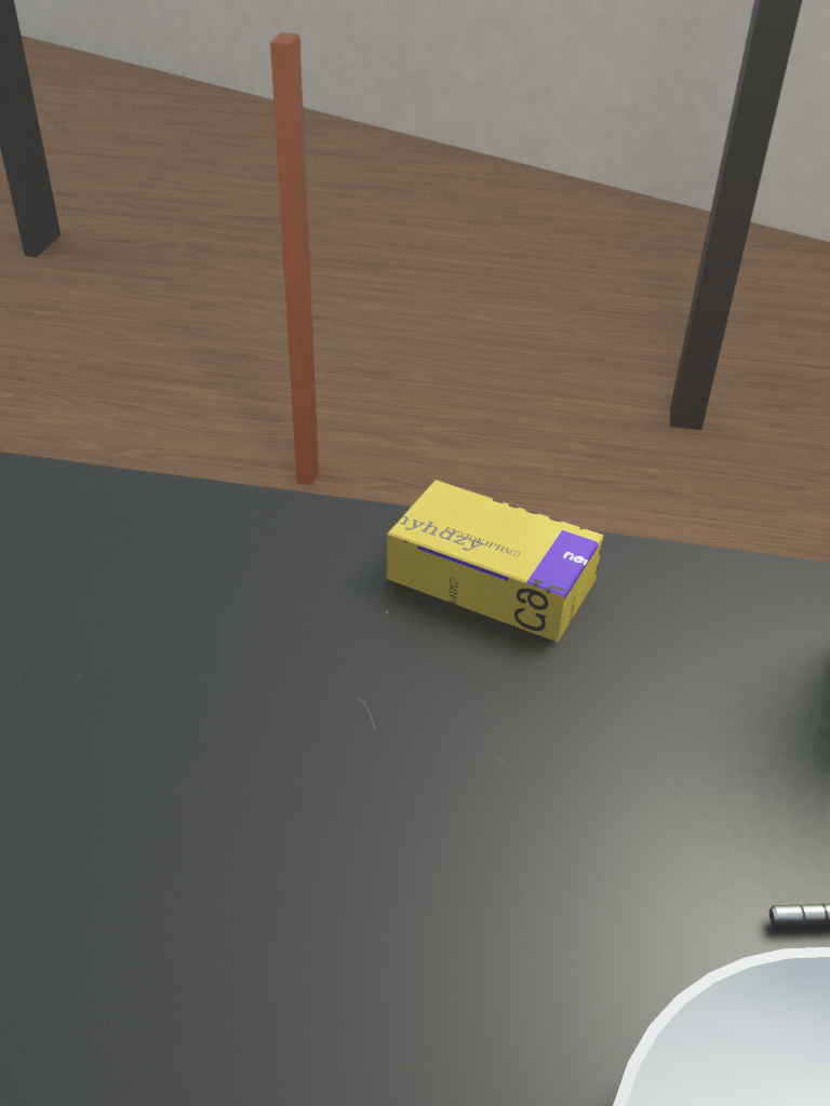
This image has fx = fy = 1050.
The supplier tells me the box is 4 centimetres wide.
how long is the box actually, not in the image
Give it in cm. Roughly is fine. 7
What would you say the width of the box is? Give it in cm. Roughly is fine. 4
